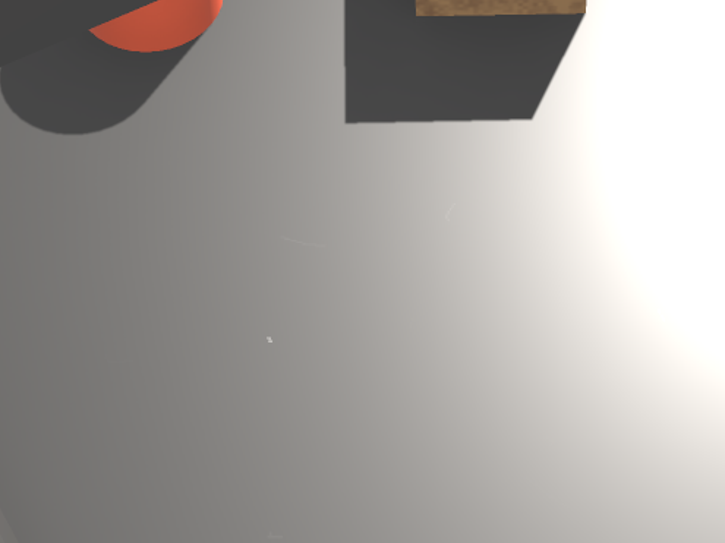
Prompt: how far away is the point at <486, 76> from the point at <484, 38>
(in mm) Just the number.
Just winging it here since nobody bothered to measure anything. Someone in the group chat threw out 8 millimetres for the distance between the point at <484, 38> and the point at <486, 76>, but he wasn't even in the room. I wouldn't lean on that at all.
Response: 9

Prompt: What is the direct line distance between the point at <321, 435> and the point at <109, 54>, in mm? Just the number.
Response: 87

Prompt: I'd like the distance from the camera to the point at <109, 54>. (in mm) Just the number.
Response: 446

